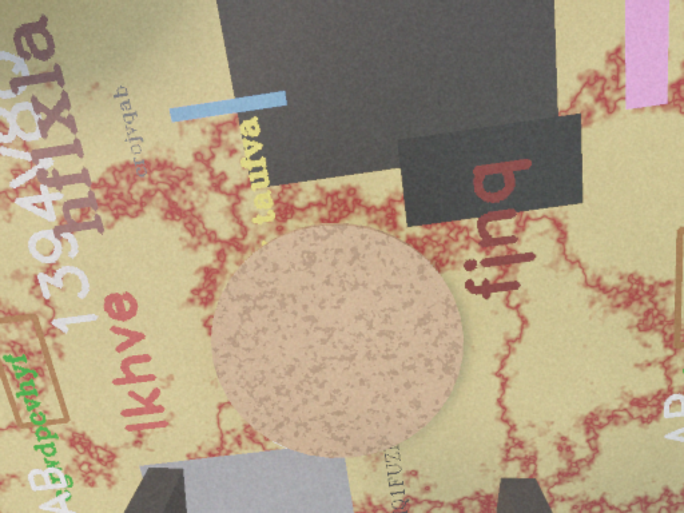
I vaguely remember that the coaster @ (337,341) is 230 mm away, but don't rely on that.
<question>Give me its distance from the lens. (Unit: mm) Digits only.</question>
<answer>171</answer>
